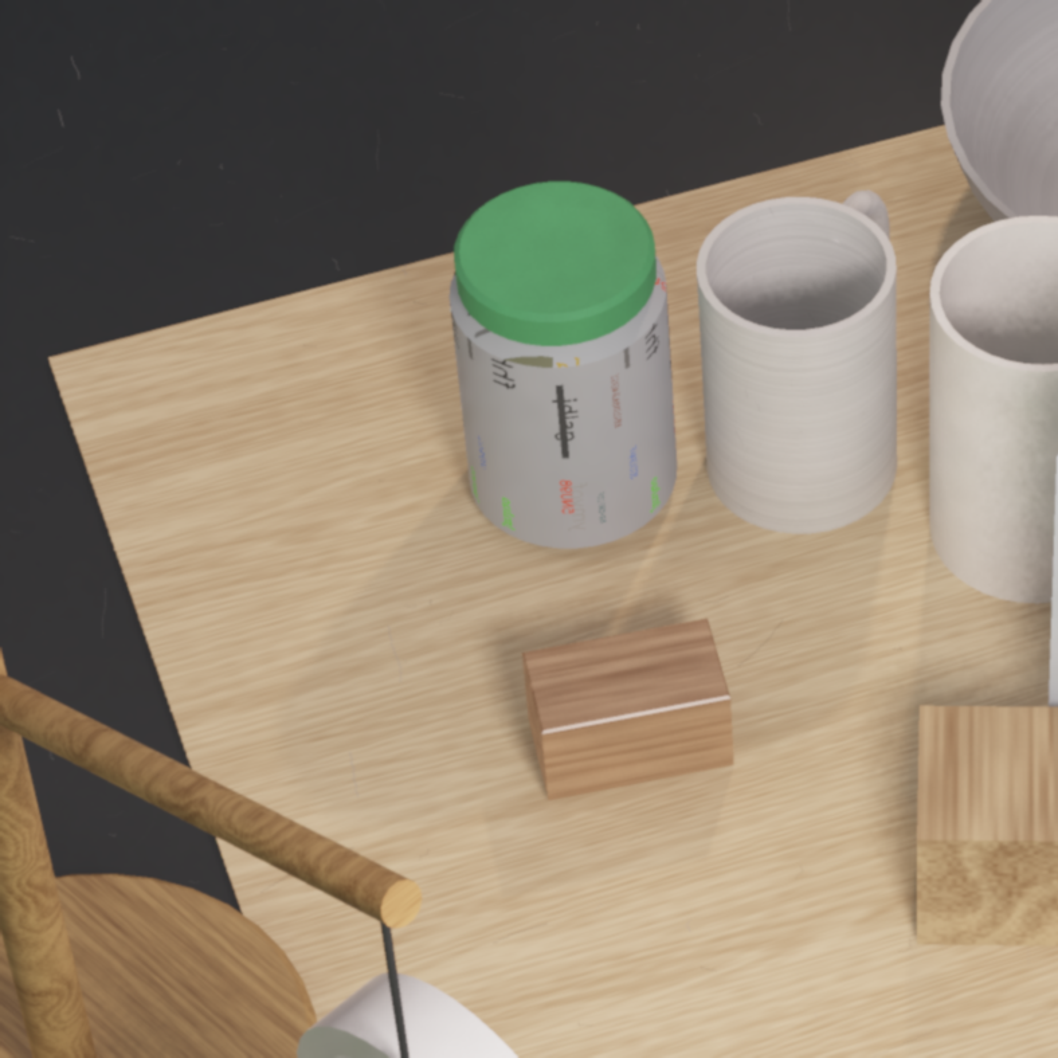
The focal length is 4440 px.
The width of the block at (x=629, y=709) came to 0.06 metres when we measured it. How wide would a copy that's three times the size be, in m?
0.18 metres.
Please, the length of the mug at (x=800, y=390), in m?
Around 0.11 metres.
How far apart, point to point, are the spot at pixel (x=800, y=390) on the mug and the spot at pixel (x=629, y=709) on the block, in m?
Around 0.12 metres.
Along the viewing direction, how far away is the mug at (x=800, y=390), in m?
Around 1.38 metres.
